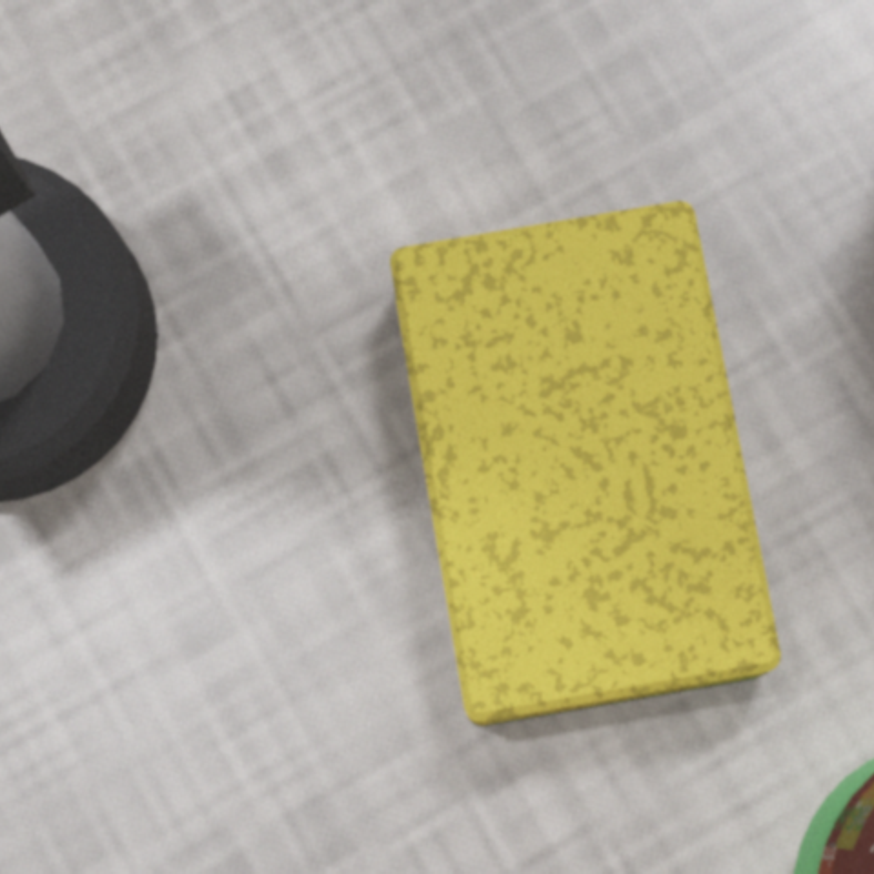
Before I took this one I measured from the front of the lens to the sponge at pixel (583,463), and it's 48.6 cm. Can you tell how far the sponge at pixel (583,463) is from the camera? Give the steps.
Distance ≈ 48.6 cm (from the question)
No estimate is needed, so the answer is 48.6 cm.
